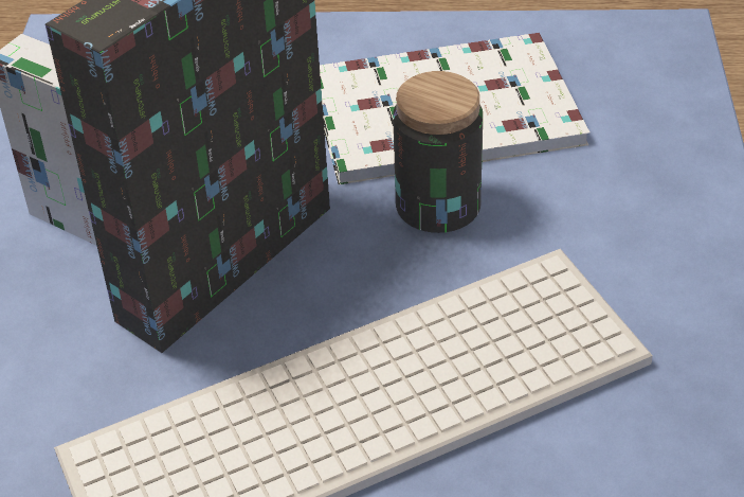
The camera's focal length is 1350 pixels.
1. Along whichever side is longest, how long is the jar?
13.7 cm
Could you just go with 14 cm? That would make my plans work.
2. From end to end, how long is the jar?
13.7 cm
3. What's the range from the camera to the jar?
108.6 cm
